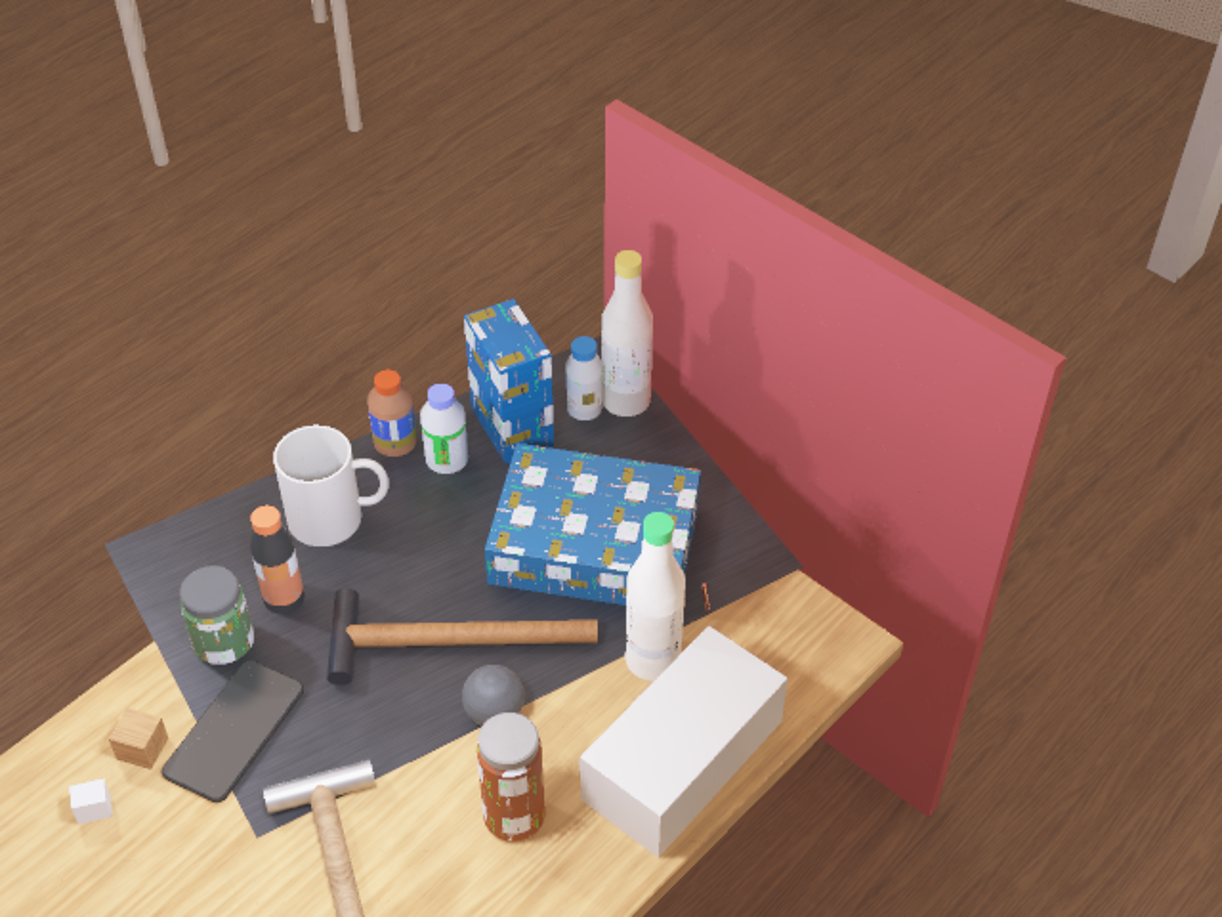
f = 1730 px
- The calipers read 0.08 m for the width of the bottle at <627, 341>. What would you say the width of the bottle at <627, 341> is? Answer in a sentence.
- That's given as 0.08 m.
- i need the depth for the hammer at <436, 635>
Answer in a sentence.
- That's 2.59 m.
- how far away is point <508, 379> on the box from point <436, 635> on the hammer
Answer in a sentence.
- I get 0.42 m.
